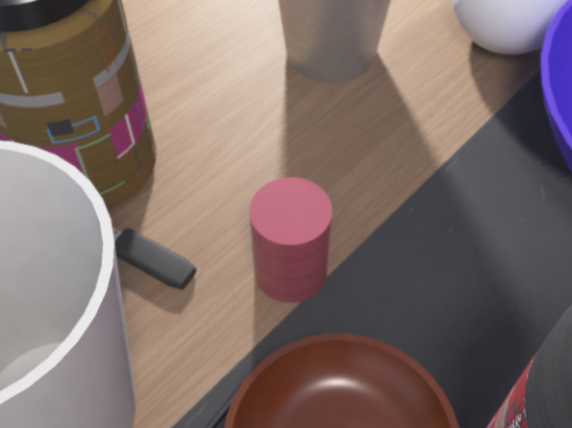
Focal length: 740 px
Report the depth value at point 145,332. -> approximately 31.7 cm
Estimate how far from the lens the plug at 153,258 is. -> approximately 32.9 cm
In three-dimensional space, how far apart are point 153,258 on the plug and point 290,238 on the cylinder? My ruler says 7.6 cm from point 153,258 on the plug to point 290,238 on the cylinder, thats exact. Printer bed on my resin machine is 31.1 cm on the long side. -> 7.6 cm
